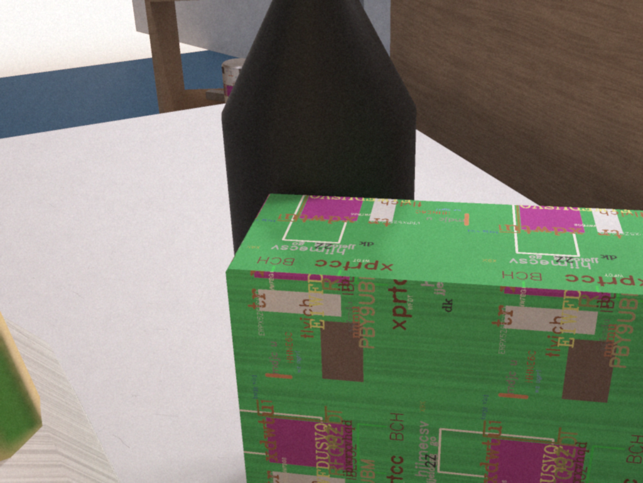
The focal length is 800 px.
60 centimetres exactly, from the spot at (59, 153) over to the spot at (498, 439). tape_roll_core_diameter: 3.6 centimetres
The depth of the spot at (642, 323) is 18.9 centimetres.
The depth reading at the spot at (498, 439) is 21.3 centimetres.
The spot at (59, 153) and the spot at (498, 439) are 60 centimetres apart.
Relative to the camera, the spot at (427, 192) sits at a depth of 62.2 centimetres.
